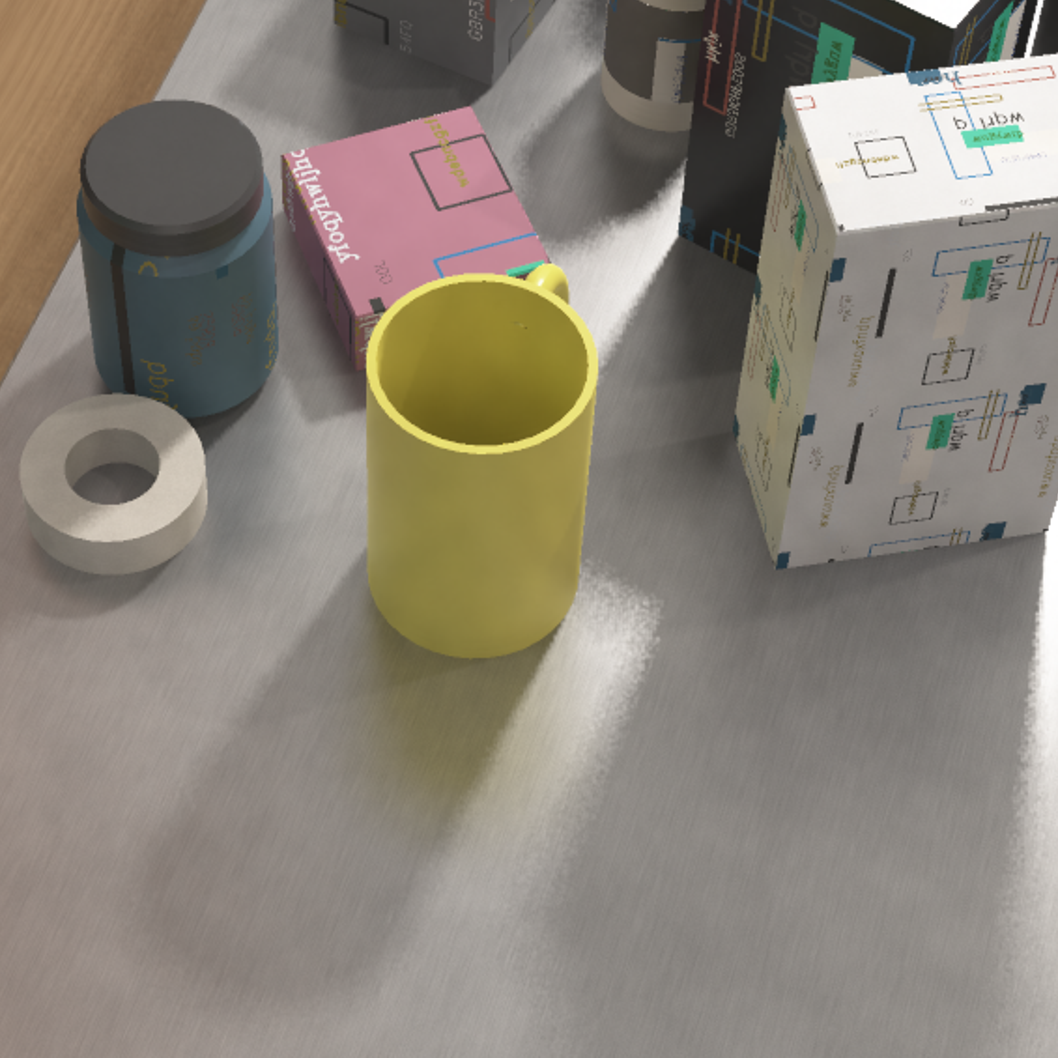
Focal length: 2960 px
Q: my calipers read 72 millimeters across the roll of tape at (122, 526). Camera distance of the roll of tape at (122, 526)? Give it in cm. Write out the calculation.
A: Actual span ≈ 7.2 cm (as stated)
Edges: (21, 485), (206, 485)
Apparent span = 206 - 21 = 185 px
Depth = focal length * actual span / apparent span = 2960 * 7.2 / 185 = 115.2 cm
